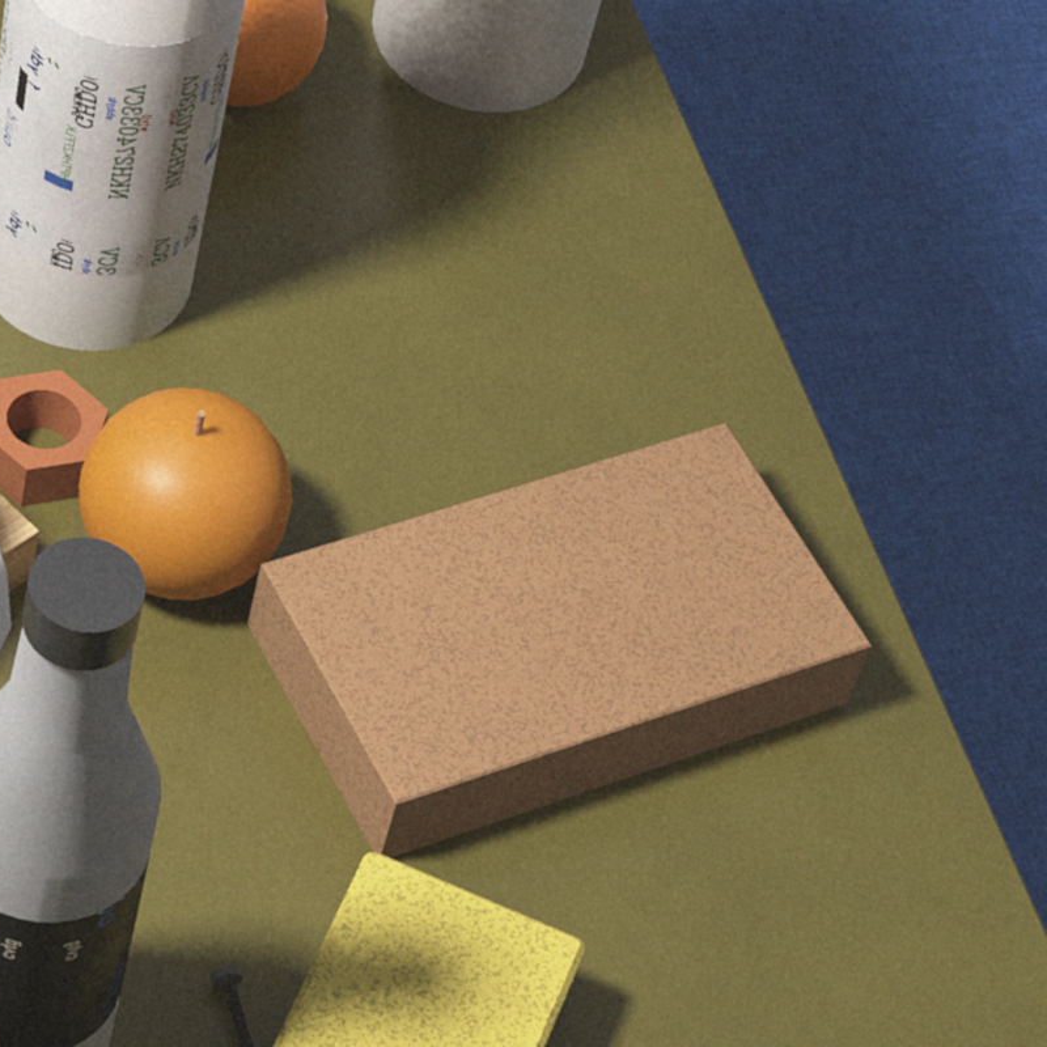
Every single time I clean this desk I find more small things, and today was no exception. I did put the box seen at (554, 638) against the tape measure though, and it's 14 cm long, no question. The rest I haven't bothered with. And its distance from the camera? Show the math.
Real span ≈ 14.0 cm (as stated)
Edges: (300, 719), (807, 548)
Span in pixels = sqrt((807 - 300)^2 + (719 - 548)^2) = 535 px
Focal length ≈ 3950 px
Depth = focal length * real span / span in pixels = 3950 * 14.0 / 535 = 103.4 cm
